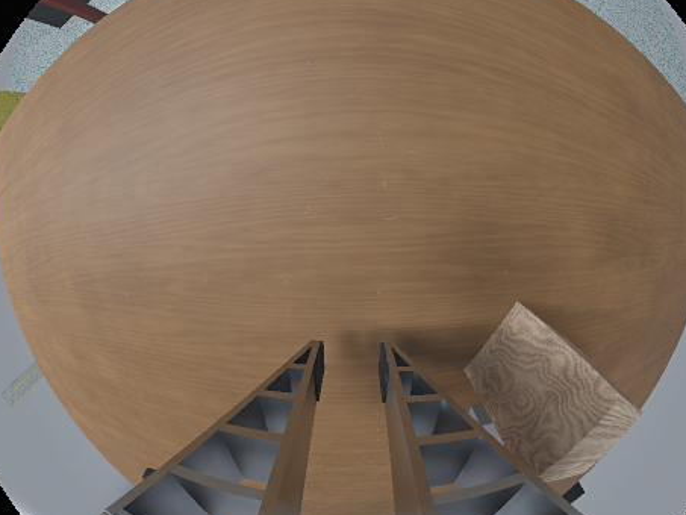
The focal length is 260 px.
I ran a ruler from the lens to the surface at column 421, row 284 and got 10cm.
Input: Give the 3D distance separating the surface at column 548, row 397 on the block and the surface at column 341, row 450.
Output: 13cm.
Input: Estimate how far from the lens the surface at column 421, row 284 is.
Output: 10cm.
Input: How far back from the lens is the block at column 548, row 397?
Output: 6cm.
